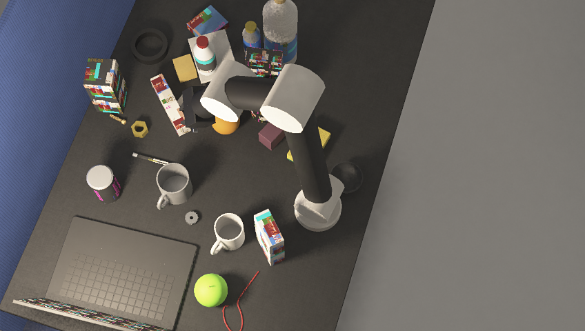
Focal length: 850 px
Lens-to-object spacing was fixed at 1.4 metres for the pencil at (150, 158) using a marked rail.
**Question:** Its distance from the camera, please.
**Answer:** 1.4 metres

